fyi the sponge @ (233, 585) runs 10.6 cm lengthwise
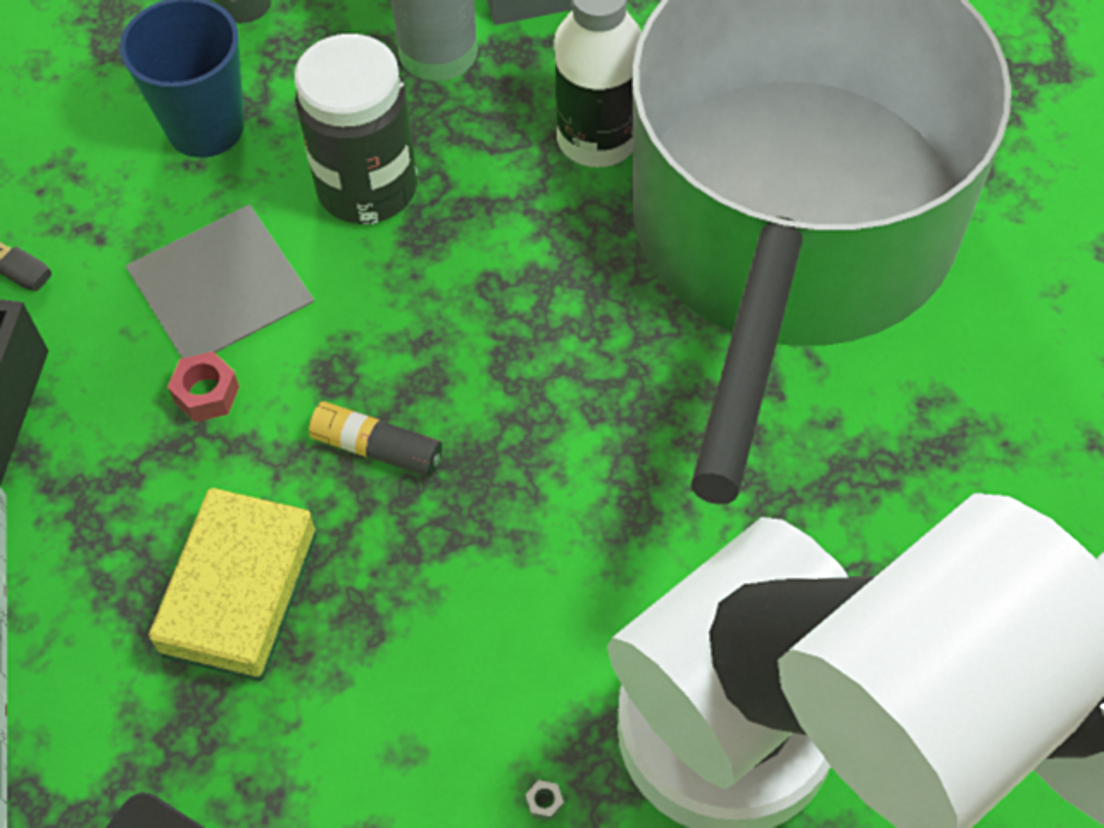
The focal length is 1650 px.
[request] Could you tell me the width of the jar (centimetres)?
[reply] 6.9 cm
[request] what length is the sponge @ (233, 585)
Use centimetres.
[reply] 10.6 cm
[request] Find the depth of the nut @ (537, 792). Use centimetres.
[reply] 94.4 cm
